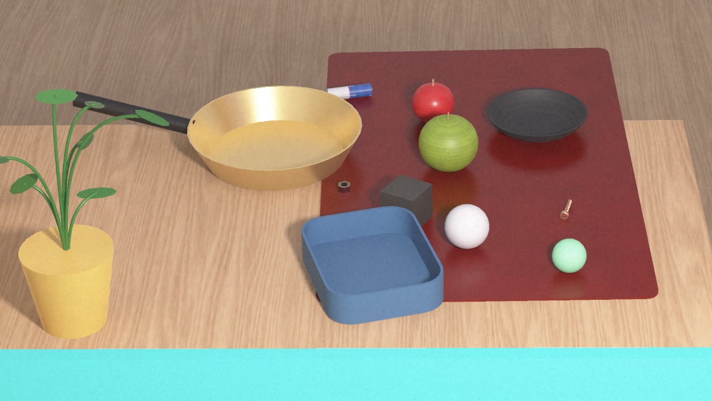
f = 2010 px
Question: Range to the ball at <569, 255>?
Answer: 248 cm.

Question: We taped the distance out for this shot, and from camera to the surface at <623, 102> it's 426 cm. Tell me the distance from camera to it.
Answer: 426 cm.

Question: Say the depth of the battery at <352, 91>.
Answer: 290 cm.

